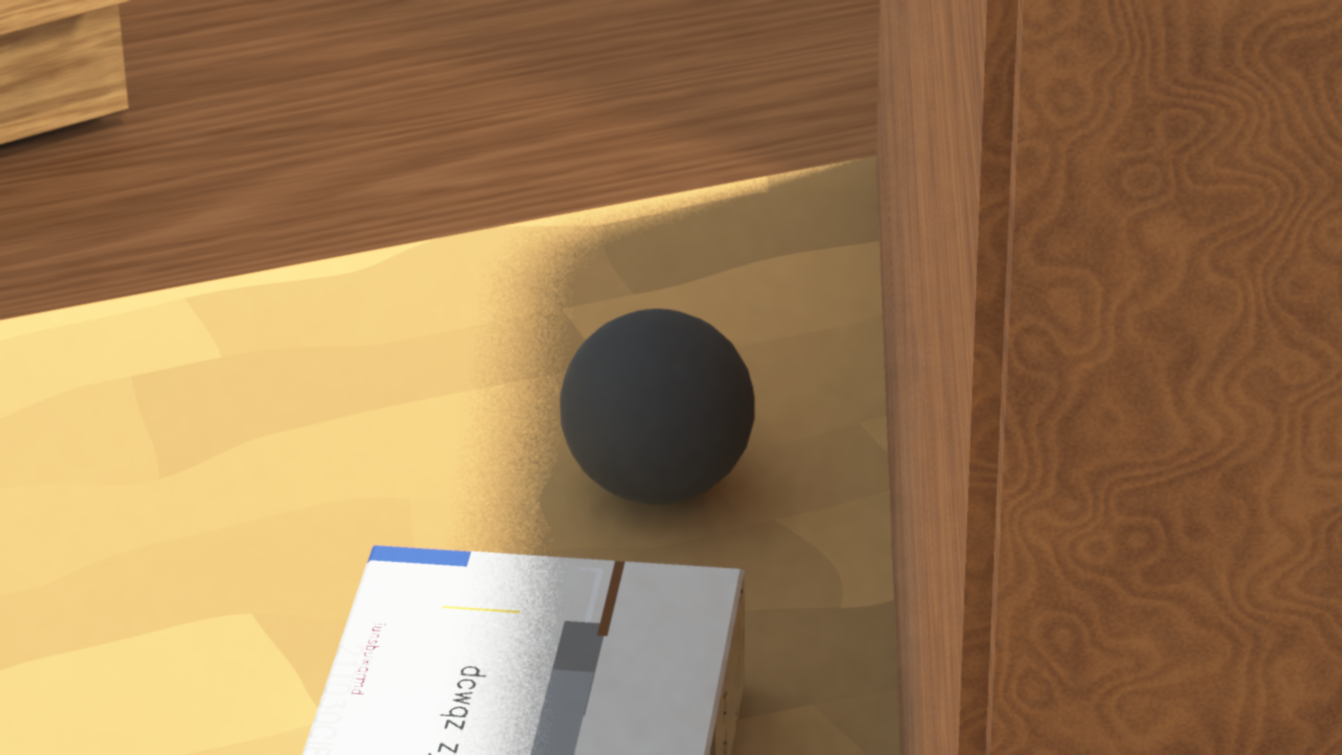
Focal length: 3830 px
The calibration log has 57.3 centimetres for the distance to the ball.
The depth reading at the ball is 57.3 centimetres.
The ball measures 2.9 centimetres across.
